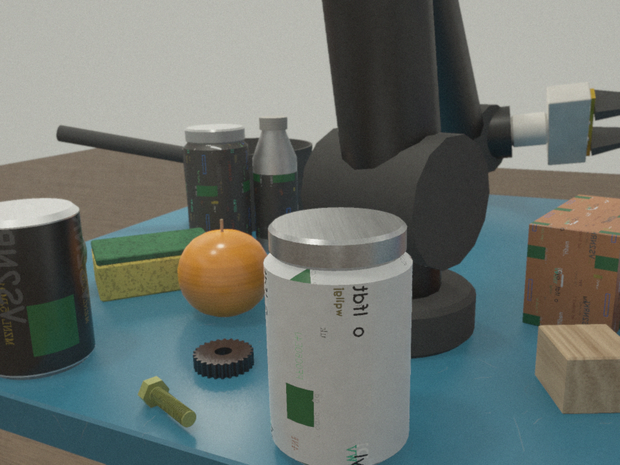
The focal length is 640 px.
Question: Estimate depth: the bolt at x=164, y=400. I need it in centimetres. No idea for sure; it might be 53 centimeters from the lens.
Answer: 37.7 cm

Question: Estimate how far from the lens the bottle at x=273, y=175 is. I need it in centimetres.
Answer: 67.5 cm

